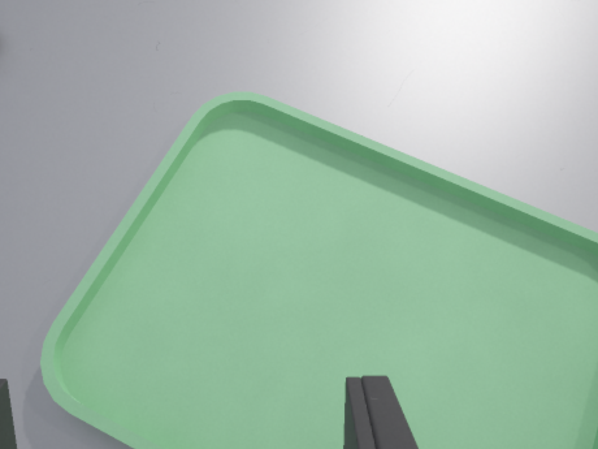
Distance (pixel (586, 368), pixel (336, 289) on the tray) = 8 centimeters.
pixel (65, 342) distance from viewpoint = 21 centimeters.
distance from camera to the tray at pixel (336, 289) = 22 centimeters.
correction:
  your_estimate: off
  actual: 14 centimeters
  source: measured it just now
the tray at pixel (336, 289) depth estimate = 14 centimeters.
